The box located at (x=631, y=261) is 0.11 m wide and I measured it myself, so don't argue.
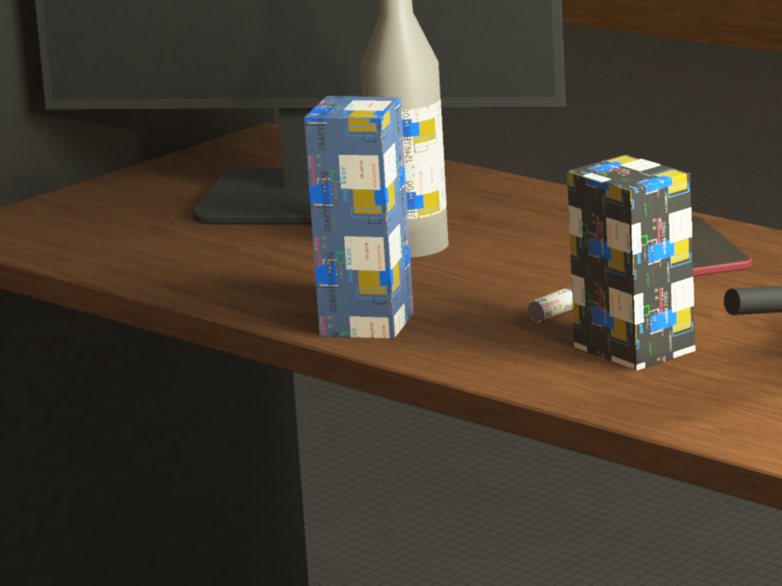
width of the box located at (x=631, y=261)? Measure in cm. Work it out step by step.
Actual size = 11.0 cm (as stated)
Answer: 11.0 cm
